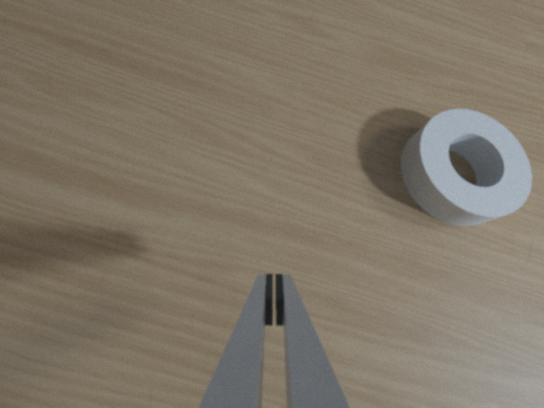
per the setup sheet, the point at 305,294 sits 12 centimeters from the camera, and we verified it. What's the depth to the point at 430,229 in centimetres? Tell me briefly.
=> 13.6 centimeters.
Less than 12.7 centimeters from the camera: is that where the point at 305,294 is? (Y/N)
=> Y
